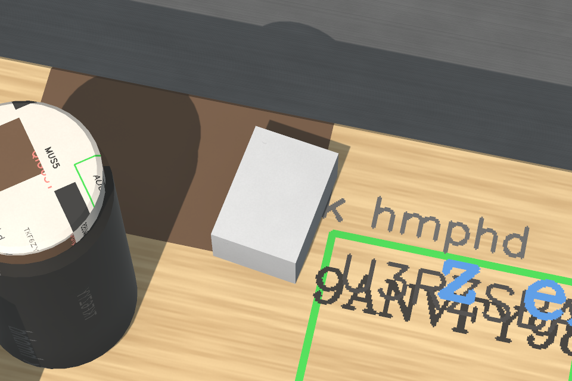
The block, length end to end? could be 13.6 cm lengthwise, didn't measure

6.2 cm

